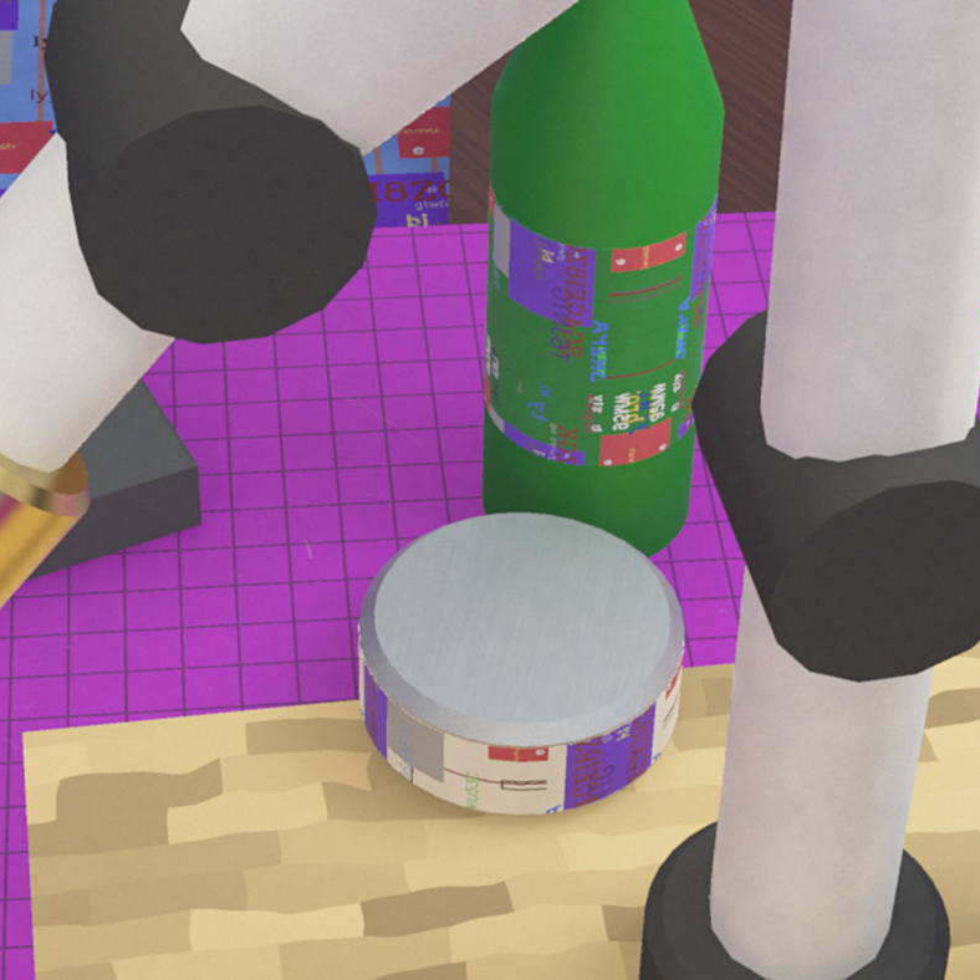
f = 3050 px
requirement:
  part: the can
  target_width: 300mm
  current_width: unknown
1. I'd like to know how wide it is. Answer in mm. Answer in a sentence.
The can measures 83mm across.
